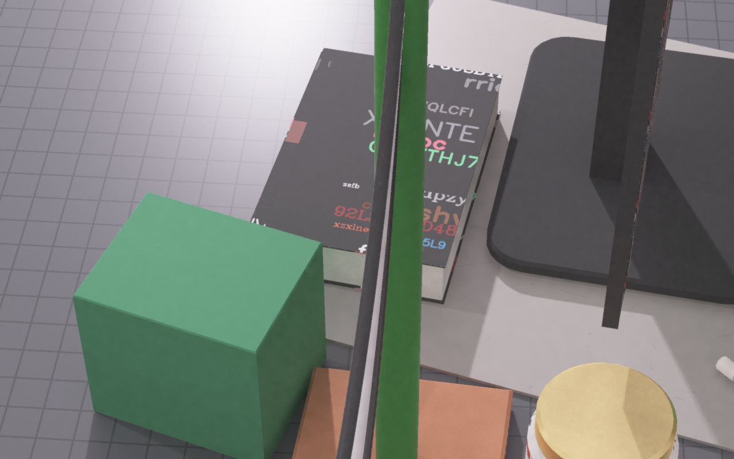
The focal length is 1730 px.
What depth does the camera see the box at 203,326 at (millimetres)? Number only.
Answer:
887
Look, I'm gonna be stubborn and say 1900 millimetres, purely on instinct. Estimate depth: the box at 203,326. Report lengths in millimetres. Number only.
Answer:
887
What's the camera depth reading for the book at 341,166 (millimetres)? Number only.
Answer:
1061
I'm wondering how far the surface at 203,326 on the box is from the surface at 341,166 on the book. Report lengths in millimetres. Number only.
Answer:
207
